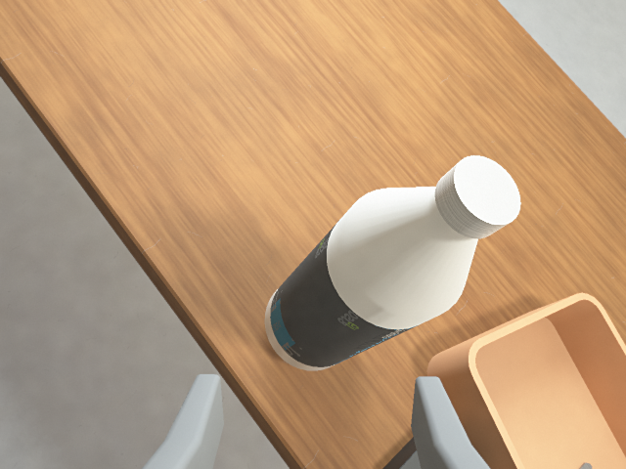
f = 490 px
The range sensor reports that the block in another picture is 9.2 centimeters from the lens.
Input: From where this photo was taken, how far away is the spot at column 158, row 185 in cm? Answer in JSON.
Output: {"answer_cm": 36.4}
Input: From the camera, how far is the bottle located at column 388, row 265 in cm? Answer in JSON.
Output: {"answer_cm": 21.4}
